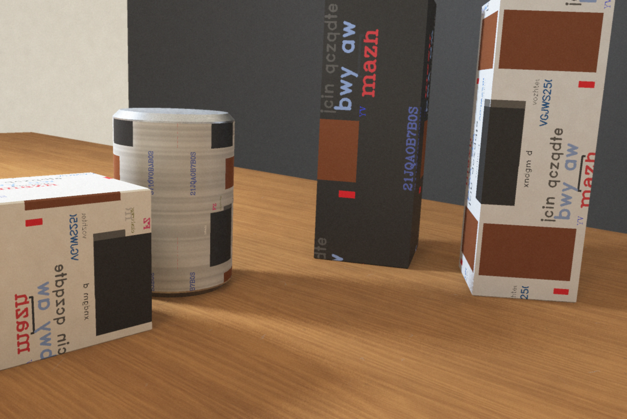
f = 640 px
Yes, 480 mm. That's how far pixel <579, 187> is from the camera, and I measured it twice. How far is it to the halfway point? 240 mm
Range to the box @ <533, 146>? 477 mm
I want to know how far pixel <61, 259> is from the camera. 358 mm
